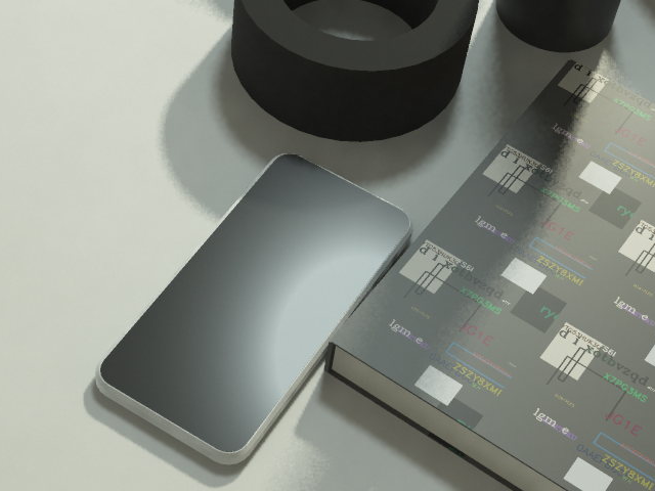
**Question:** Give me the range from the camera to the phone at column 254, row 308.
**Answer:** Approx. 26 in.

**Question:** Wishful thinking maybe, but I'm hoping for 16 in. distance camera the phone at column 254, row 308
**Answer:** Approx. 26 in.

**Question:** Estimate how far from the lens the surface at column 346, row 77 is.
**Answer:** Approx. 27 in.

